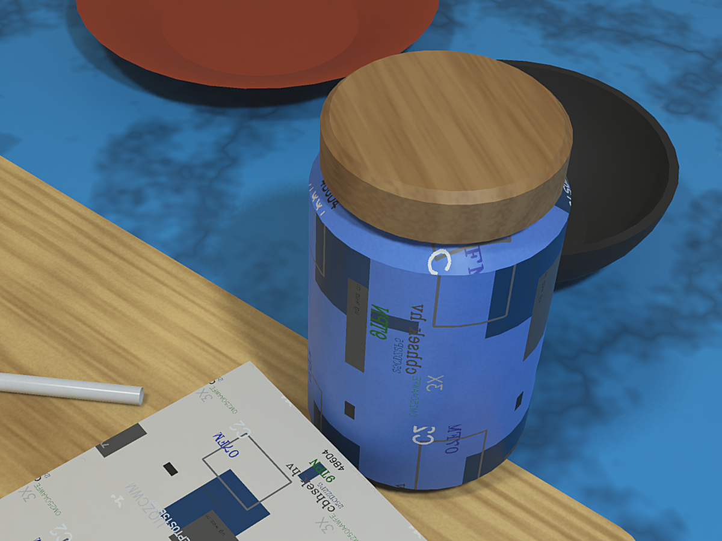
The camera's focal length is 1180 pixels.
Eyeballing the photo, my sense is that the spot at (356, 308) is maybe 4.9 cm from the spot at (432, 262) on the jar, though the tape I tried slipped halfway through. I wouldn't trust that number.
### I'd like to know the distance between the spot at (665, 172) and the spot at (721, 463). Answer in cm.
9.5 cm

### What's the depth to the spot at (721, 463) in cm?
32.7 cm

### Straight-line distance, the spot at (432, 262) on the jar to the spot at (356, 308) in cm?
2.6 cm

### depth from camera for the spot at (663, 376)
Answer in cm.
34.9 cm

